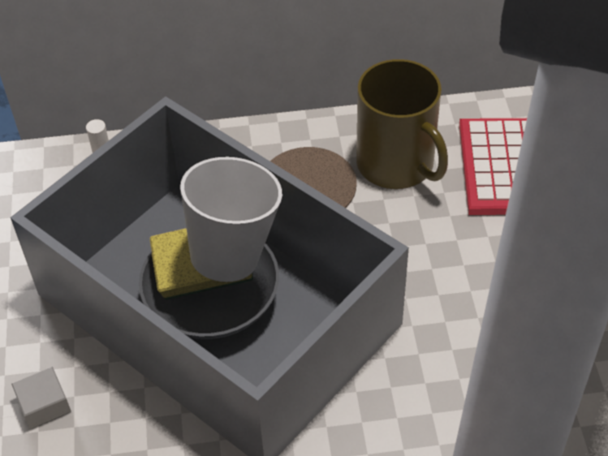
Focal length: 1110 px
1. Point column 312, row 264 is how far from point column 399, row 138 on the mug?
Somewhere around 15.5 centimeters.
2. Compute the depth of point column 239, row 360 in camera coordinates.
Estimated at 104.2 centimeters.
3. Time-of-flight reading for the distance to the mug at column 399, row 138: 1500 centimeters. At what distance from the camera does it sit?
It looks closer to 111.5 centimeters, so I'd double-check that 1500 centimeters.
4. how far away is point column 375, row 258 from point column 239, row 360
I get 16.3 centimeters.
